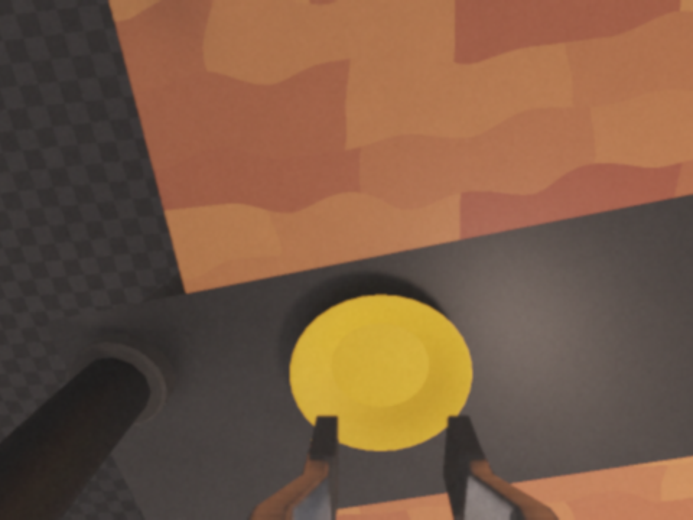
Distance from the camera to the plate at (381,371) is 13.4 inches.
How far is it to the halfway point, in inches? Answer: 6.7
